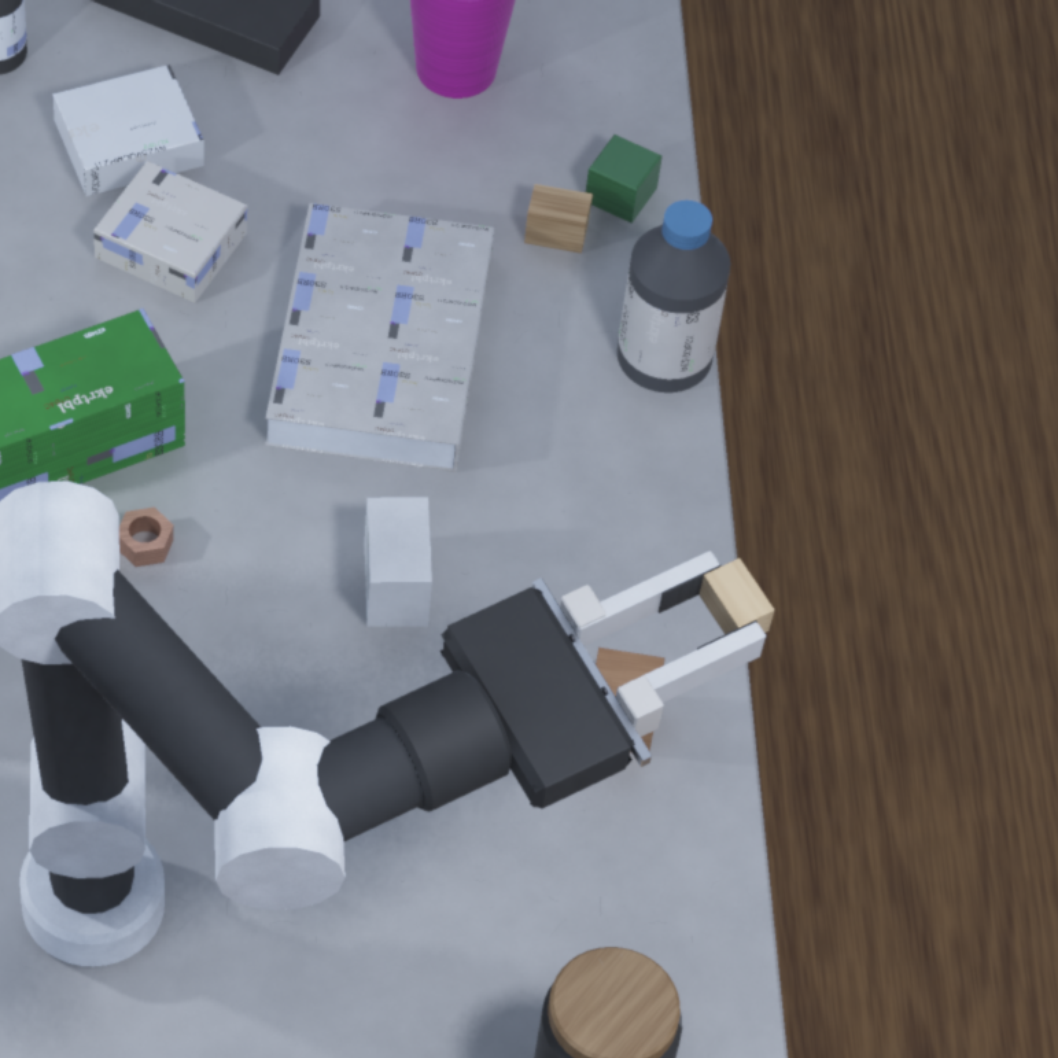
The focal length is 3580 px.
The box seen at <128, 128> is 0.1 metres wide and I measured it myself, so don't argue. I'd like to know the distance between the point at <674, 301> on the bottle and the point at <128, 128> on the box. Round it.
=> around 0.5 metres
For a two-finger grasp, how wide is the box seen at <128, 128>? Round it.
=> 0.1 metres
